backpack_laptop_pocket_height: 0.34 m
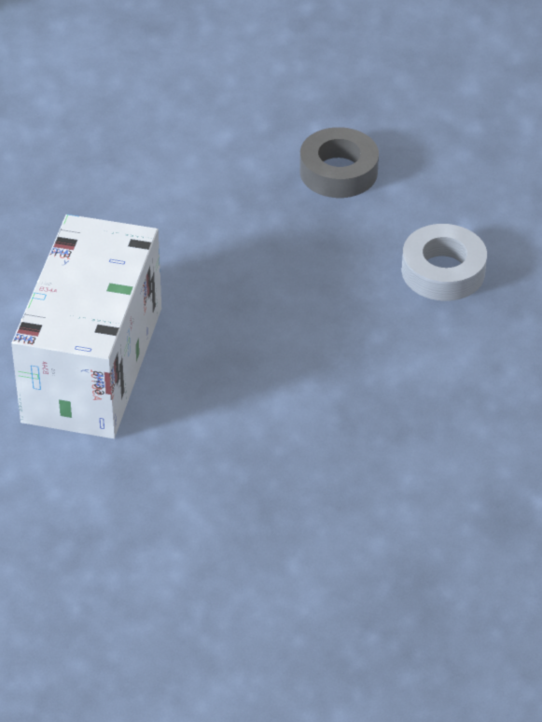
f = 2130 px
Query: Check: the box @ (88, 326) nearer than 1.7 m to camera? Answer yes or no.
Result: Yes.
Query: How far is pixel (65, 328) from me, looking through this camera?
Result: 1.38 m.
